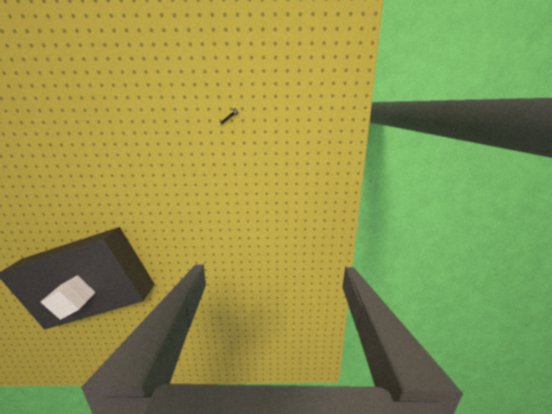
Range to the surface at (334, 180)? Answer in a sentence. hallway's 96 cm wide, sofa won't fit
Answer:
The camera is separated from the surface at (334, 180) by 39.4 cm.
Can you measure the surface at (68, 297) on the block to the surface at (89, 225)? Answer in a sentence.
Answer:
The distance from the surface at (68, 297) on the block to the surface at (89, 225) is 11 cm.
